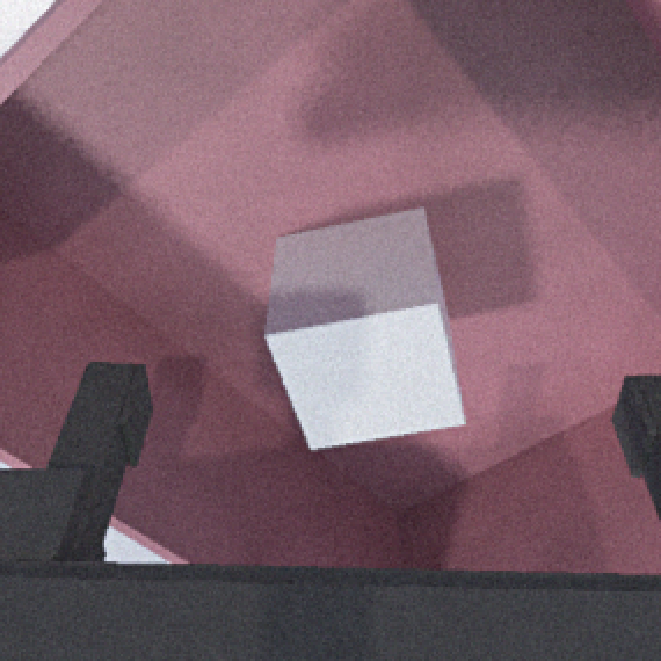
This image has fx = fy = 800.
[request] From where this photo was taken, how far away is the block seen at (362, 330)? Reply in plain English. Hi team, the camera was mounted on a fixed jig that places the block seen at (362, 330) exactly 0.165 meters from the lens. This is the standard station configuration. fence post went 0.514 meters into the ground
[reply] 0.165 meters.
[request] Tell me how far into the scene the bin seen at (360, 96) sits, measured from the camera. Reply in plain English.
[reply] The camera is 0.169 meters from the bin seen at (360, 96).
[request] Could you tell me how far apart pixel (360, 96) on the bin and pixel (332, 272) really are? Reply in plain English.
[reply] I get 0.039 meters.
